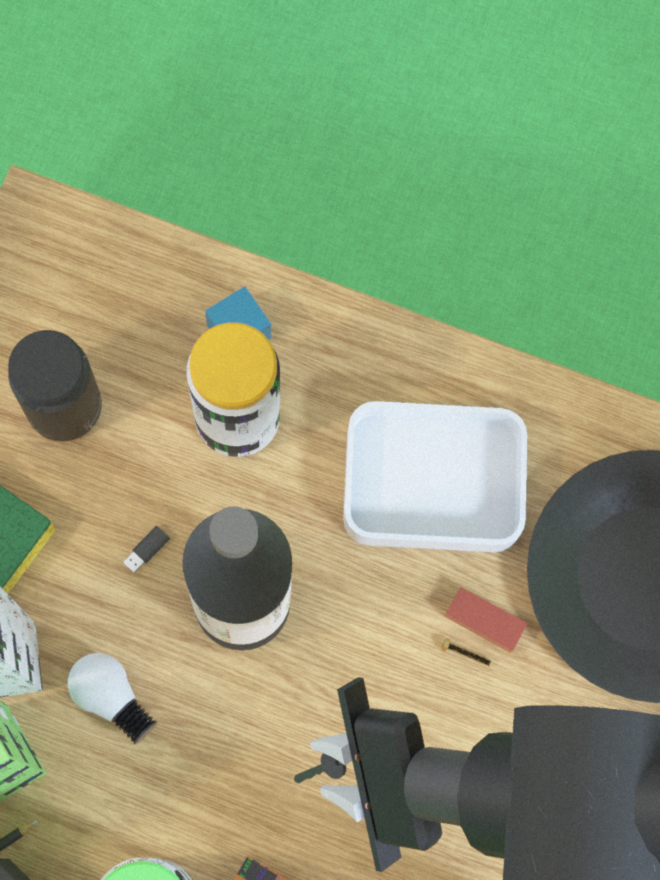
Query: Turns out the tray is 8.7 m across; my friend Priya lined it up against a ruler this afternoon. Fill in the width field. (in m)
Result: 8.7 m can't be right. It looks like about 0.14 m.
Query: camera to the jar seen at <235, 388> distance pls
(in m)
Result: 1.23 m
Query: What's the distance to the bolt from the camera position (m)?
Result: 1.34 m
